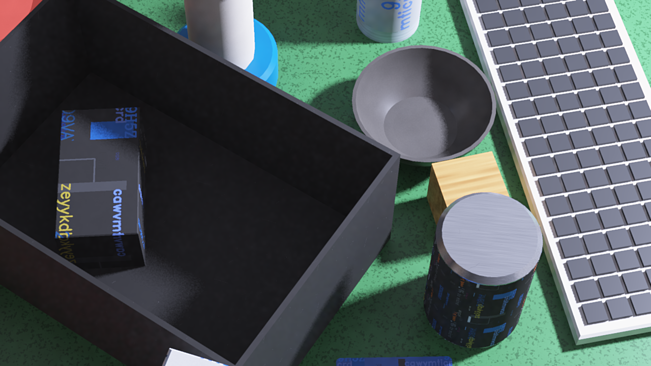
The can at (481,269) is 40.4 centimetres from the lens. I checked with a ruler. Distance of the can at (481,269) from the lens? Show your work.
Distance from the camera ~ 40.4 cm (your figure)
No estimate is needed, so the answer is 40.4 cm.
